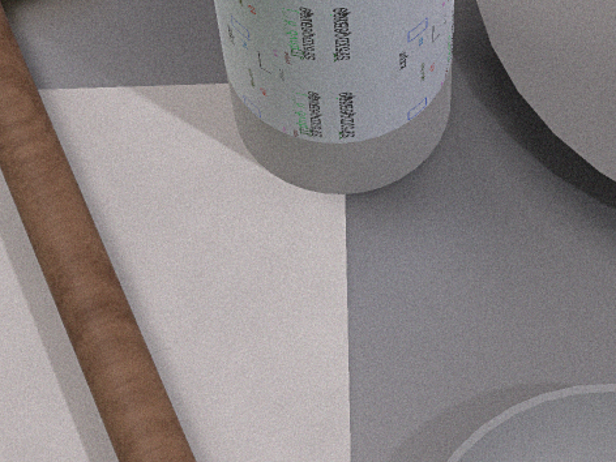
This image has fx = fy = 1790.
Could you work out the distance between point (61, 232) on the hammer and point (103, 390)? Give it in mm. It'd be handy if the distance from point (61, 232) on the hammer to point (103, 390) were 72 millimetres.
65
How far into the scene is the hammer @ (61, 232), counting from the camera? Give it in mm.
669
